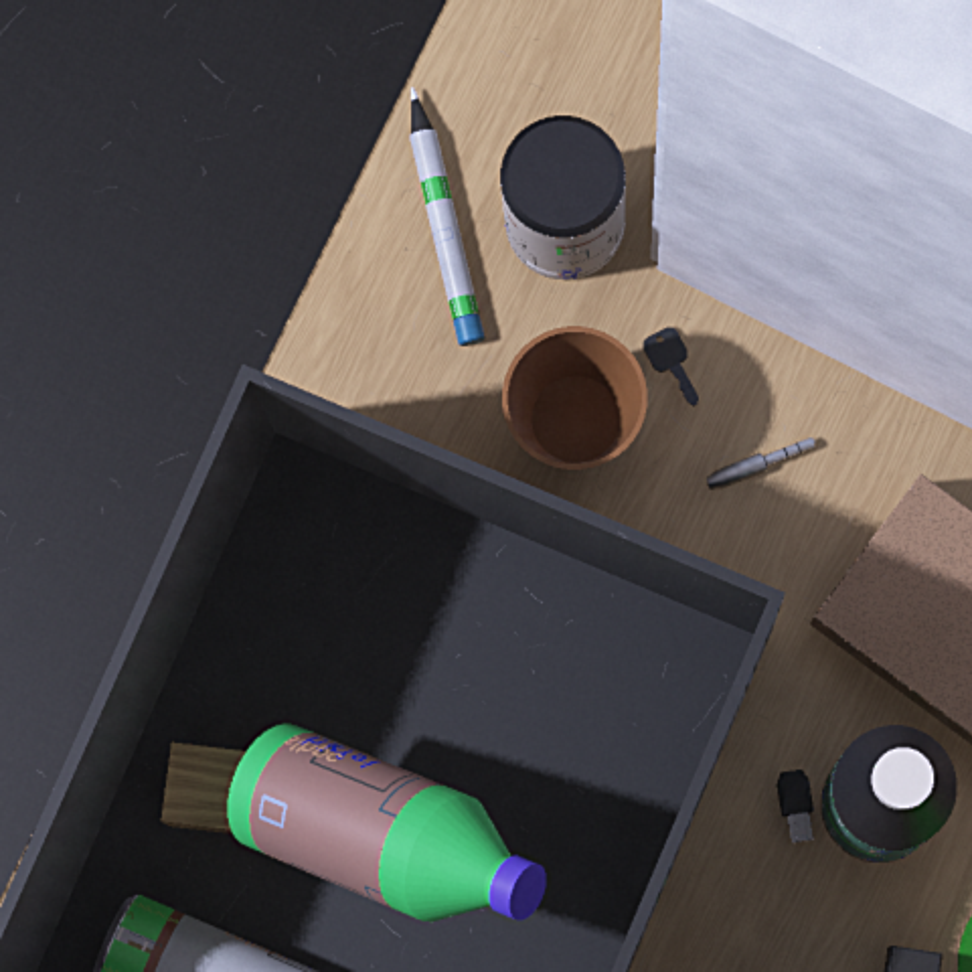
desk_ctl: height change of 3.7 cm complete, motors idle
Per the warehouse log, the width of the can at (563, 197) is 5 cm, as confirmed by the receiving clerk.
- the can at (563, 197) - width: 5 cm
